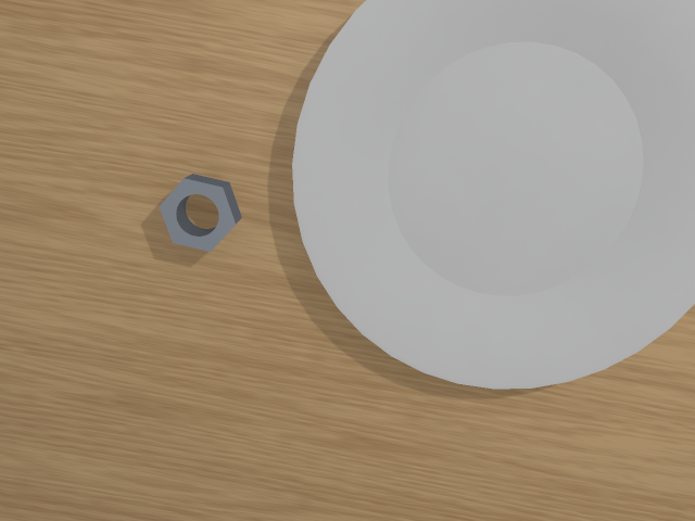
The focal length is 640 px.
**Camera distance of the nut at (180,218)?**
37 cm

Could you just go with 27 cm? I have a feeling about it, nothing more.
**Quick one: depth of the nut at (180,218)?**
37 cm

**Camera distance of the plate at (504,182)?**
37.1 cm

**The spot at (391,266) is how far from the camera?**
38 cm

